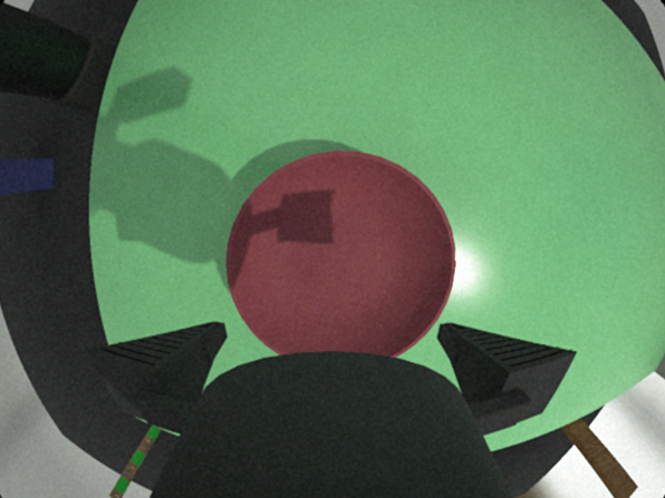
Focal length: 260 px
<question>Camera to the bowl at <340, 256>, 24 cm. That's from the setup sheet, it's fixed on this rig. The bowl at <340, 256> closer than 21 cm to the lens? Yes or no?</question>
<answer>no</answer>
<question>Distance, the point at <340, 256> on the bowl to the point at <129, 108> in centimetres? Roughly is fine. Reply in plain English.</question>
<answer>The segment joining the point at <340, 256> on the bowl and the point at <129, 108> has a length of 30 cm.</answer>
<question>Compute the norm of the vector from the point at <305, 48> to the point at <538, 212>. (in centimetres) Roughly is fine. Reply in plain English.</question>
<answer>From the point at <305, 48> to the point at <538, 212> it is 32 cm.</answer>
